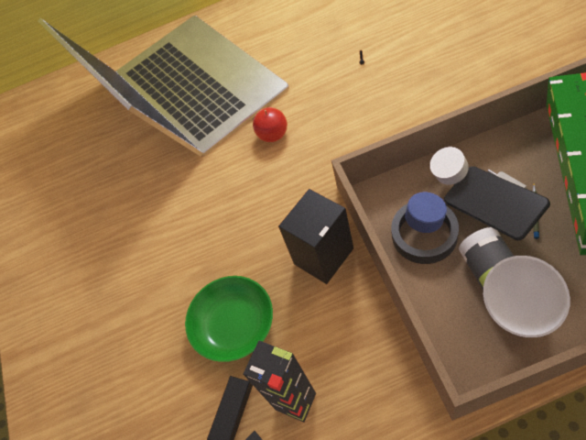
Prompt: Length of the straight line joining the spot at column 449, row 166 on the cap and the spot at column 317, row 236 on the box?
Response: 24.1 centimeters.

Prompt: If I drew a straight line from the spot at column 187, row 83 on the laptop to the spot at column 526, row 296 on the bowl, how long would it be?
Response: 73.3 centimeters.

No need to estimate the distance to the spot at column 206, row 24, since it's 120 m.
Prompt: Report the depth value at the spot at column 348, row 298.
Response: 86.1 centimeters.

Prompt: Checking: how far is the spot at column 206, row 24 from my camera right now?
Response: I think there's been a mix-up: it looks like 121.6 centimeters, not 120 m.

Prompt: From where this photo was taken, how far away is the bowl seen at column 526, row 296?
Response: 74.1 centimeters.

